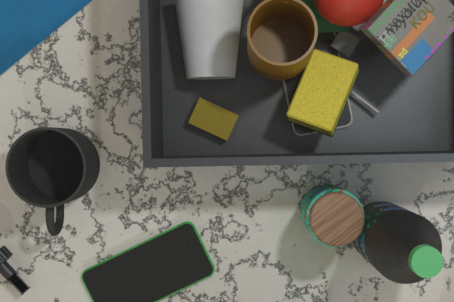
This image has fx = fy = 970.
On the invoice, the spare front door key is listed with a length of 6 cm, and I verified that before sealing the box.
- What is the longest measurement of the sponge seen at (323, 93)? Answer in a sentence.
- I make the sponge seen at (323, 93) about 9 cm.
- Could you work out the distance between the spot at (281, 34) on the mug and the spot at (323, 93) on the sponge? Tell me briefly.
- roughly 8 cm
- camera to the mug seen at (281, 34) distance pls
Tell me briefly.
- Estimated at 111 cm.
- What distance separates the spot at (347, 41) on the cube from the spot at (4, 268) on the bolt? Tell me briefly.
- Just about 50 cm.
